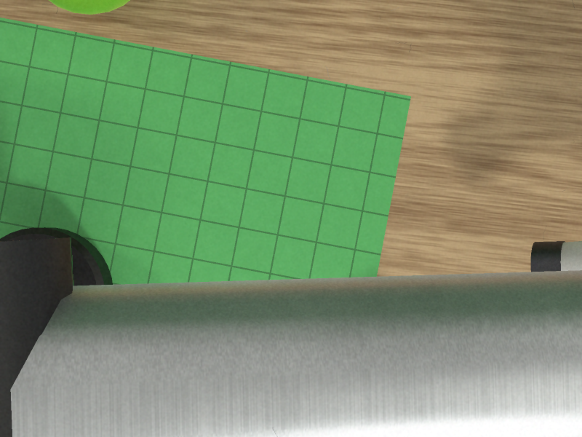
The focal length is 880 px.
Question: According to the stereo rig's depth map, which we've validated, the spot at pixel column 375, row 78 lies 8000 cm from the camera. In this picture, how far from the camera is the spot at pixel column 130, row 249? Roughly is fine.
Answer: Approx. 60 cm.

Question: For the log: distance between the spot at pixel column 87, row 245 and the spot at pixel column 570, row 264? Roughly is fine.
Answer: Approx. 30 cm.

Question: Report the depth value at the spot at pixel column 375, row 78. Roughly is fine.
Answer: Roughly 60 cm. The 8000 cm figure must have the wrong number or unit.

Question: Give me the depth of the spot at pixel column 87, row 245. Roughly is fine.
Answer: Approx. 58 cm.

